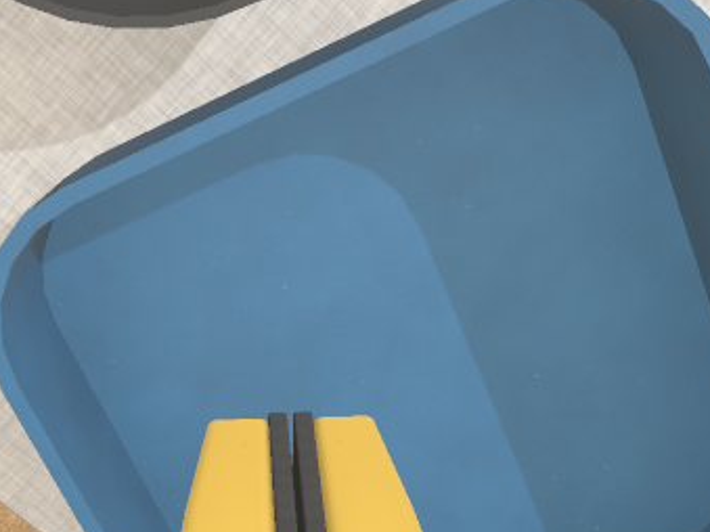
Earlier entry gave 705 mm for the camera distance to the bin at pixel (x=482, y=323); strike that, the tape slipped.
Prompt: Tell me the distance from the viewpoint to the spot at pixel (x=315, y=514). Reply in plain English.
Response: Around 97 mm.

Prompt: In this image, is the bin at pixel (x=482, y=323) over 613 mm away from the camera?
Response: nope

